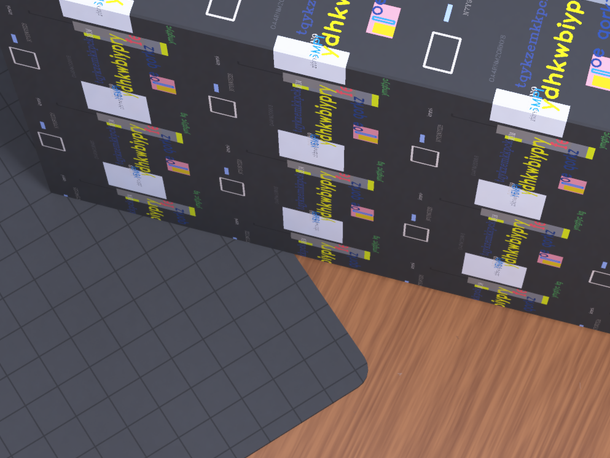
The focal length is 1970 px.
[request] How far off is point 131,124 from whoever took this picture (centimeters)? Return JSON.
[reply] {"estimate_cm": 77.5}
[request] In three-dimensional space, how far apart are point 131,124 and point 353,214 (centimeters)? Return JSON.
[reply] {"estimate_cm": 9.7}
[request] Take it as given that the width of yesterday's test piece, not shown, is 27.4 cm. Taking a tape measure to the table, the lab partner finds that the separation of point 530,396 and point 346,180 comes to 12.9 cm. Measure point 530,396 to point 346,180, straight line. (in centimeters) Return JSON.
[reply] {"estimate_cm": 12.9}
